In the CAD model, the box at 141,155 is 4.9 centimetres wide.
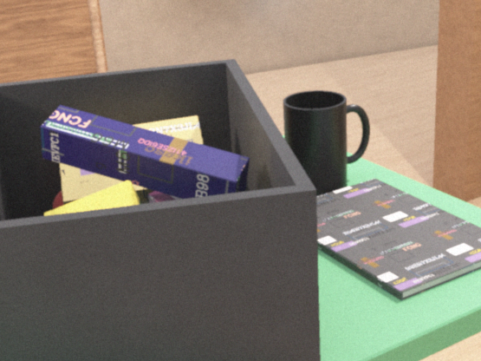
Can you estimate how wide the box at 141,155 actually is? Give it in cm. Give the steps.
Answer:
Physical span = 4.9 cm (from the question)
No estimate is needed, so the answer is 4.9 cm.
